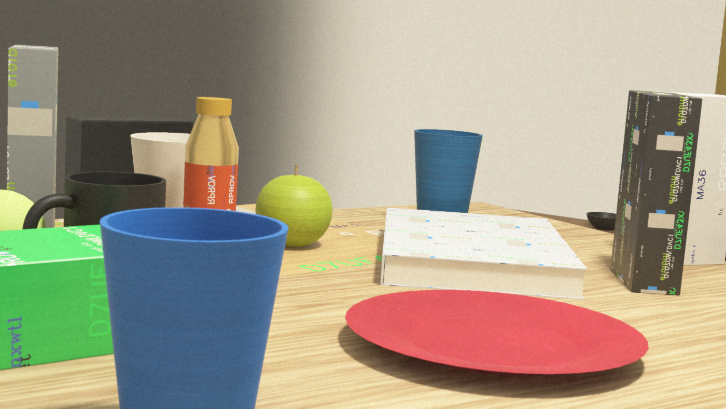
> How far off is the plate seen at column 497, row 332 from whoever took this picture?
72.1 cm
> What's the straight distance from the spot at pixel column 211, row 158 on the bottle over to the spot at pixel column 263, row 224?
37.3 cm
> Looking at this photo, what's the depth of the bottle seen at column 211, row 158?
89.3 cm
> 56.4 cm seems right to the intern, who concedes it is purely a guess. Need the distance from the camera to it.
89.3 cm
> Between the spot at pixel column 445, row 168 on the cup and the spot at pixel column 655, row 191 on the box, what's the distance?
26.7 cm
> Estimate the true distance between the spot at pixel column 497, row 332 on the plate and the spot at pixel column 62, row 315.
28.8 cm
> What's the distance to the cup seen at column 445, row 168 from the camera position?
108.9 cm
